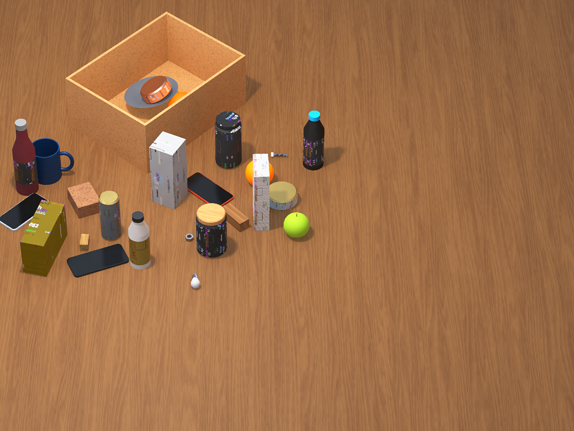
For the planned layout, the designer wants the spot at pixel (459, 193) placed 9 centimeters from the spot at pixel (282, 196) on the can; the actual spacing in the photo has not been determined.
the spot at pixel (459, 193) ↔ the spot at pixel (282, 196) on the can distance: 48 centimeters
